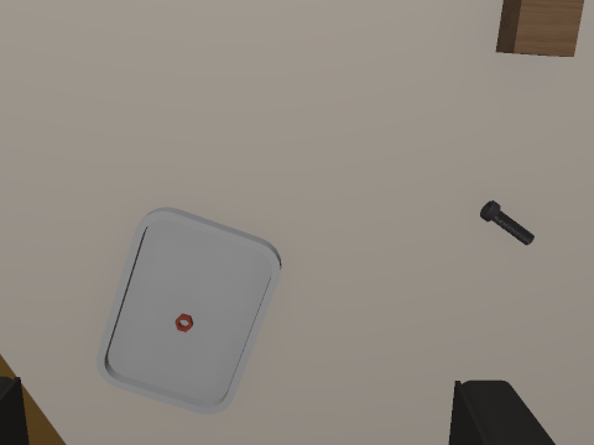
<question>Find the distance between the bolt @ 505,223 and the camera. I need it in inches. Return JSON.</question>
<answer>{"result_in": 13.9}</answer>
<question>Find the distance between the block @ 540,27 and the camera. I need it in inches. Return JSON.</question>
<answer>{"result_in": 11.9}</answer>
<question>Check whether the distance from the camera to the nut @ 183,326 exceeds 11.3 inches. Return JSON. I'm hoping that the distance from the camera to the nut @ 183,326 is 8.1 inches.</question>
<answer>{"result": true}</answer>
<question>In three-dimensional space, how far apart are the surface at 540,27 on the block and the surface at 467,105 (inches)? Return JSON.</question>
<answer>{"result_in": 2.3}</answer>
